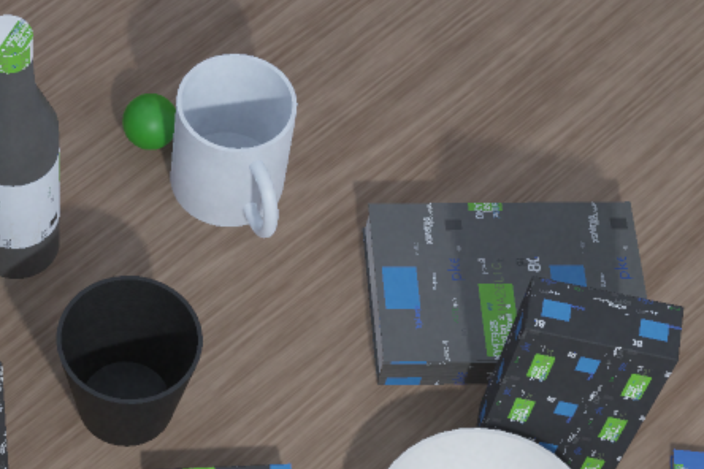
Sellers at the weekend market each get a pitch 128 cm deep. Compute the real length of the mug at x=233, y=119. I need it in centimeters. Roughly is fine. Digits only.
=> 12
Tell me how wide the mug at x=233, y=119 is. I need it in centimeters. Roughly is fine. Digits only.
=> 8
